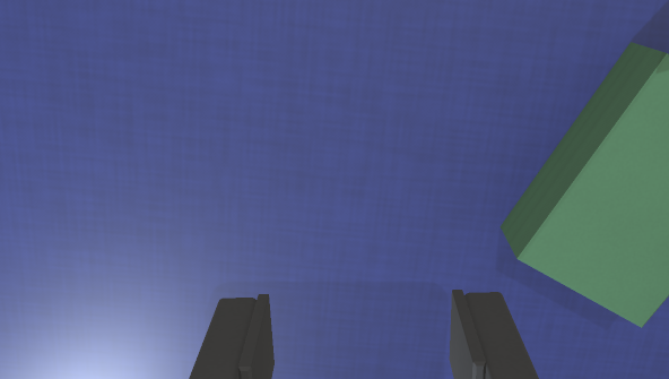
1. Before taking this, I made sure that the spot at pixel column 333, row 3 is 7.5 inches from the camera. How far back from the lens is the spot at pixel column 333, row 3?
7.5 inches
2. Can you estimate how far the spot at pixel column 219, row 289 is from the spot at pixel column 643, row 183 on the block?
5.3 inches
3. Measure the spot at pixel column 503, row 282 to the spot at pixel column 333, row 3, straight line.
4.1 inches
